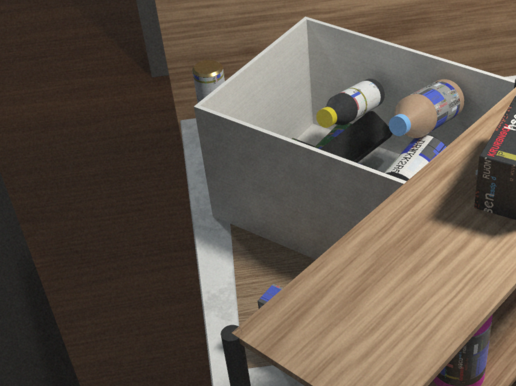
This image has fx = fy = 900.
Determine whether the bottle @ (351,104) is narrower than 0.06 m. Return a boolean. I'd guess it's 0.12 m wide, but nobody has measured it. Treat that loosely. True.
